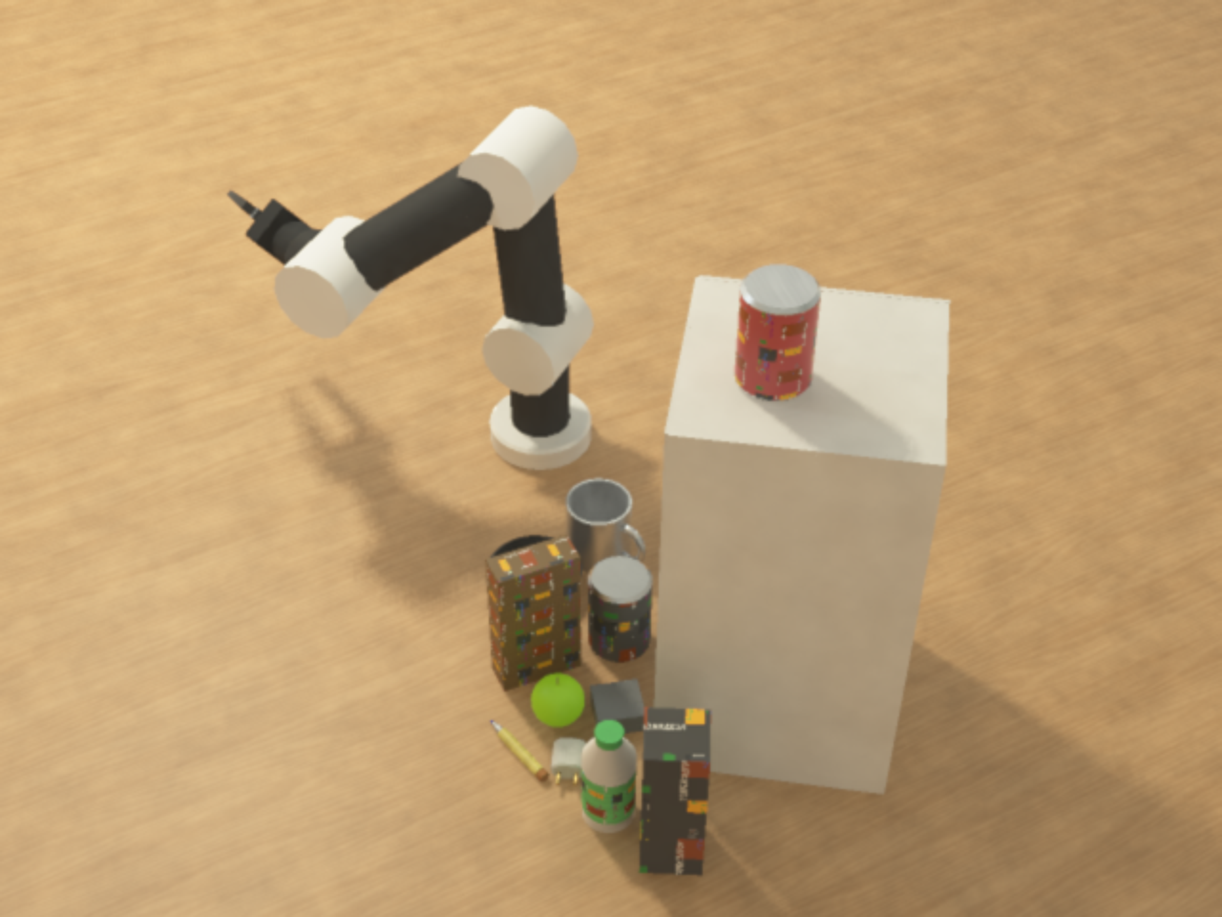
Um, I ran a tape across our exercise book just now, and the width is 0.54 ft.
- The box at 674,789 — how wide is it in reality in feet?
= 0.2
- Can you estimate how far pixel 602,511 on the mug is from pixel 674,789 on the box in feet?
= 1.7
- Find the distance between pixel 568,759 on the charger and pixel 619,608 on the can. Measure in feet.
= 0.6
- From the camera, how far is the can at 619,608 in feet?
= 6.4
